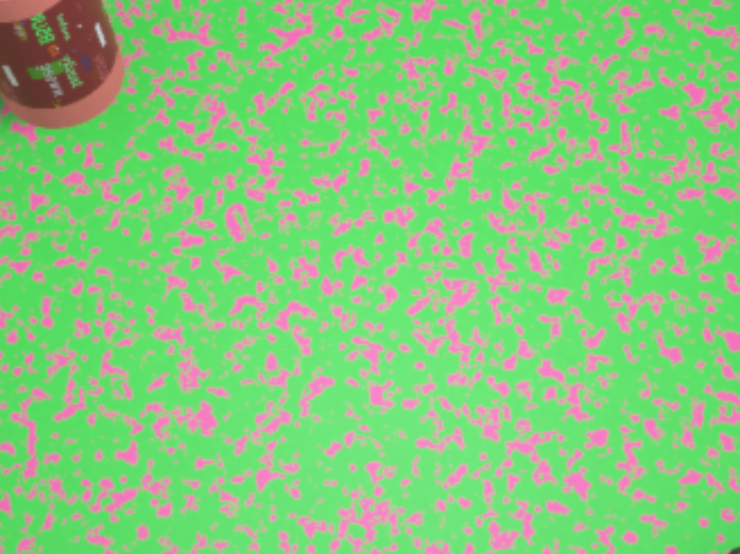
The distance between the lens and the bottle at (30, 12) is 13.2 inches.
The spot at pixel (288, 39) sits 16.6 inches from the camera.
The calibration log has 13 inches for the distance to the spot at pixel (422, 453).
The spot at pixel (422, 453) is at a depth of 13 inches.
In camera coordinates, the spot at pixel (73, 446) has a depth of 12.9 inches.
